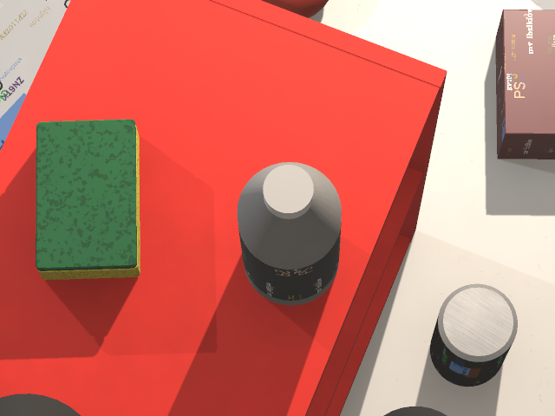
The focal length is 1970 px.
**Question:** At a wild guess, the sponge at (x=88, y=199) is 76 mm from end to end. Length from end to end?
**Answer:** 106 mm

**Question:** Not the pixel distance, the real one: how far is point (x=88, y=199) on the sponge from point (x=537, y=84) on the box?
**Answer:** 560 mm

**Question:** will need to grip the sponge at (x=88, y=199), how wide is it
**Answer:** 69 mm

